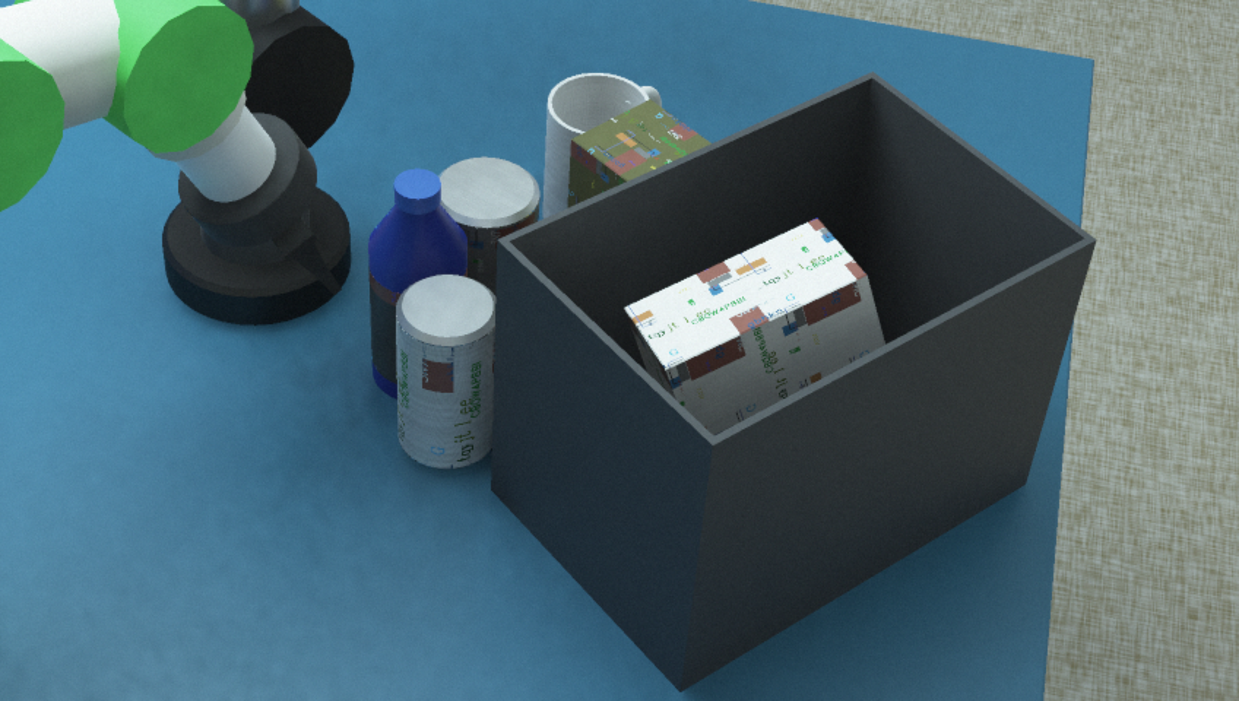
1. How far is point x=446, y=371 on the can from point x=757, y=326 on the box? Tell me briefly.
Approximately 0.7 feet.
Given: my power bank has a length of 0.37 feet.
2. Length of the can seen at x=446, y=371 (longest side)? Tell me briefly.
Somewhere around 0.4 feet.
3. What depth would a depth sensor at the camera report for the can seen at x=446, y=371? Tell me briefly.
Looks like 4.3 feet.
